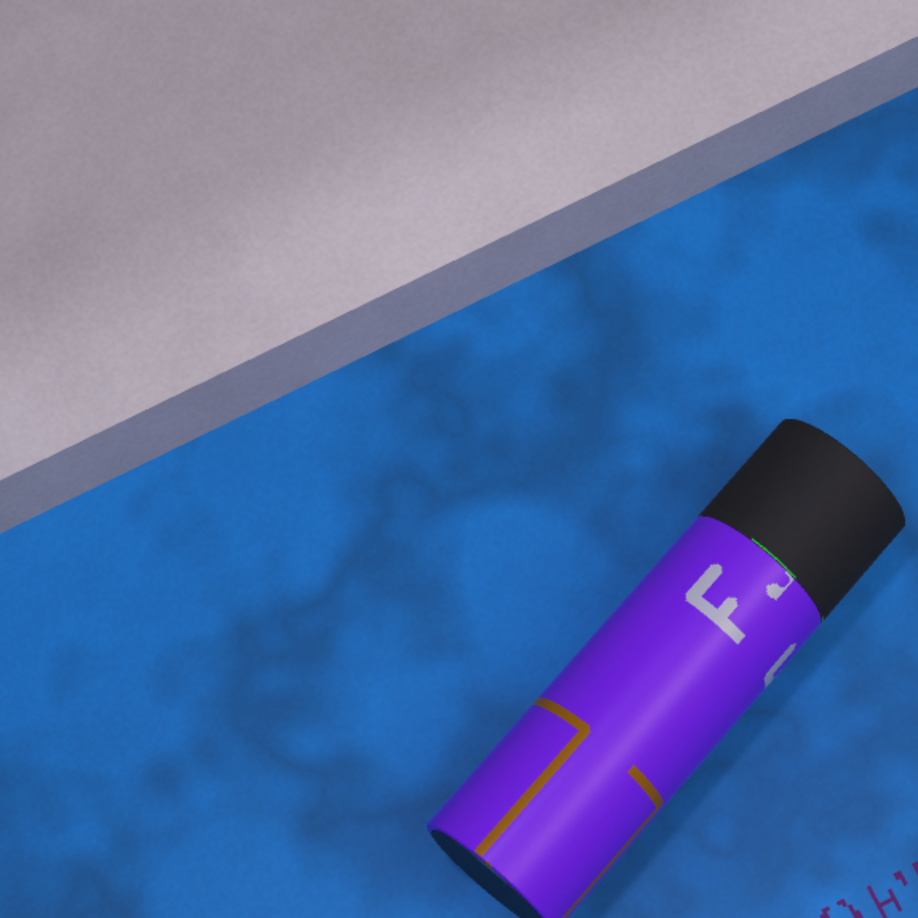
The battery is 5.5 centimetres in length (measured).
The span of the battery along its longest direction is 5.5 centimetres.
